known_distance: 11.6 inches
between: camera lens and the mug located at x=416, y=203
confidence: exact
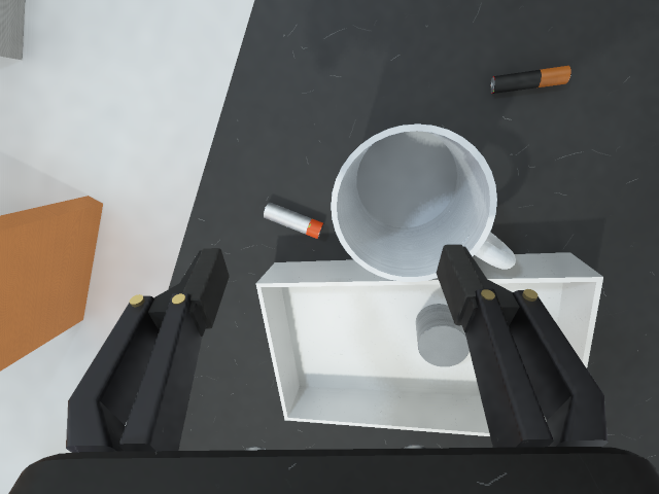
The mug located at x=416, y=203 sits 11.6 inches from the camera.
